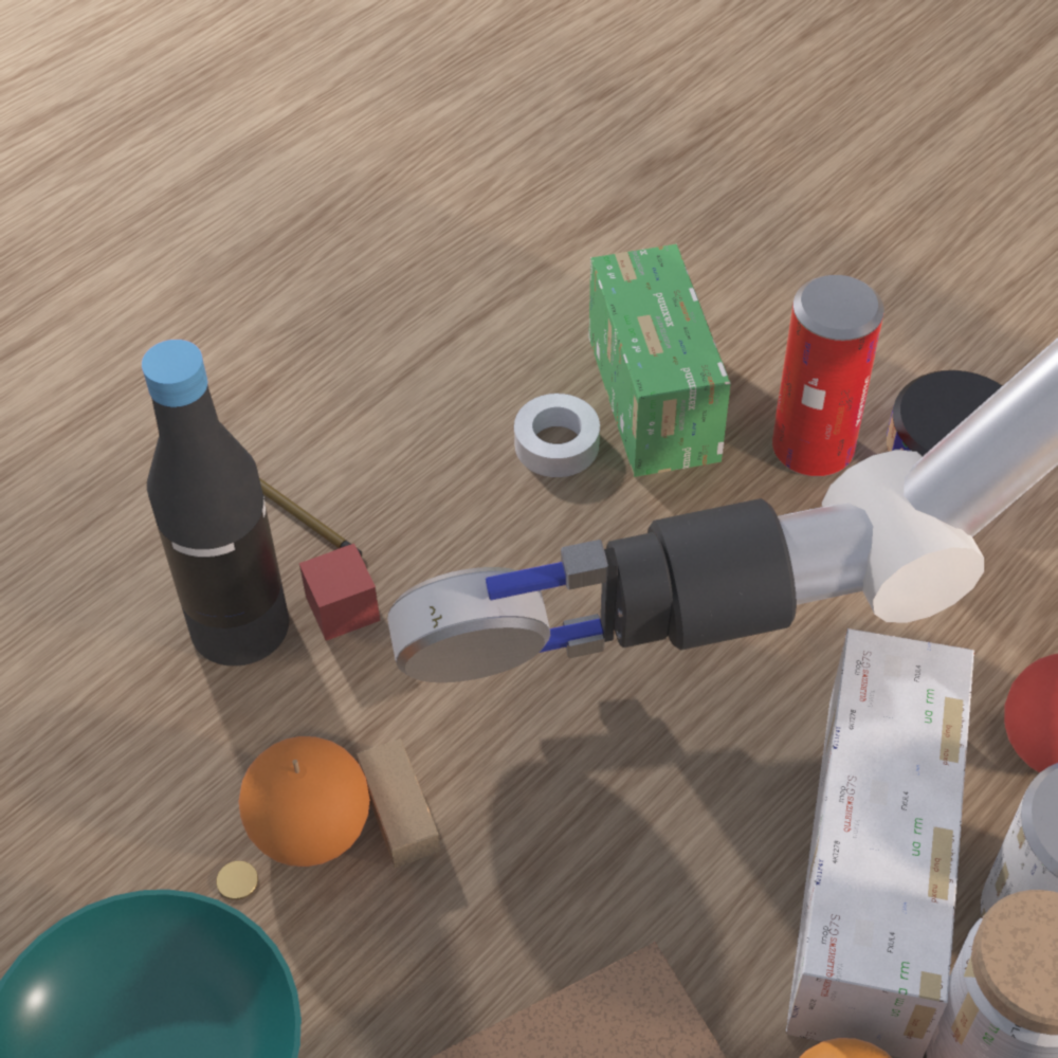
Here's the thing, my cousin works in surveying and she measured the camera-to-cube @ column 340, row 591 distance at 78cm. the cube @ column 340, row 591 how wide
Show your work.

Distance from the camera ≈ 78.0 cm (from the question)
Edges: (309, 603), (371, 580)
Span in pixels = sqrt((371 - 309)^2 + (603 - 580)^2) = 66 px
Focal length ≈ 1730 px
Actual span = distance from the camera * span in pixels / focal length = 78.0 * 66 / 1730 = 3.0 cm
